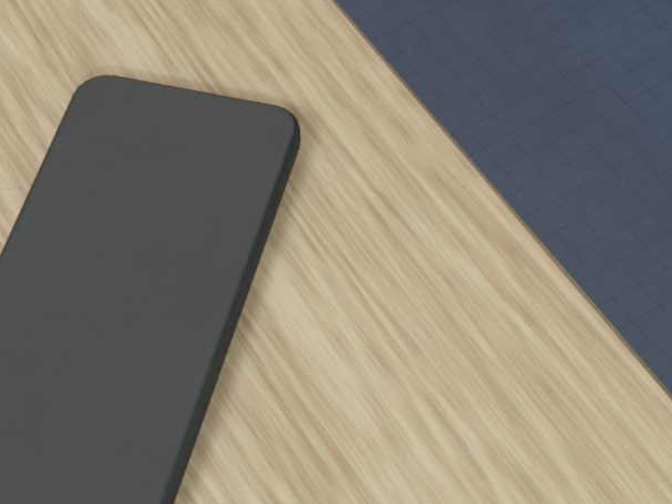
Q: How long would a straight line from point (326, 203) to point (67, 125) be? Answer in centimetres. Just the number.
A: 7.9
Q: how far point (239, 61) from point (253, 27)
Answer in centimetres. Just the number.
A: 1.4
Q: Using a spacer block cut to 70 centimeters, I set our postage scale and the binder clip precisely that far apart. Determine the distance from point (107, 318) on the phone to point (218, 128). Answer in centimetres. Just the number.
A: 6.9
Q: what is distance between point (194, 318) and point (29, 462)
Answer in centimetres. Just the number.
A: 5.8
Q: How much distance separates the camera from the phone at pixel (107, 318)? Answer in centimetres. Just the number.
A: 41.9
